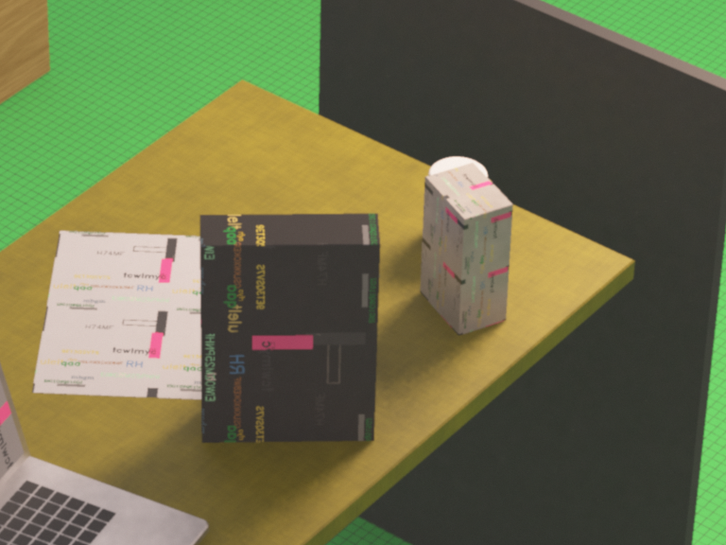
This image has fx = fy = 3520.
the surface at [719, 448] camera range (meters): 5.1
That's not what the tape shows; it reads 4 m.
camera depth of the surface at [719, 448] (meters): 4
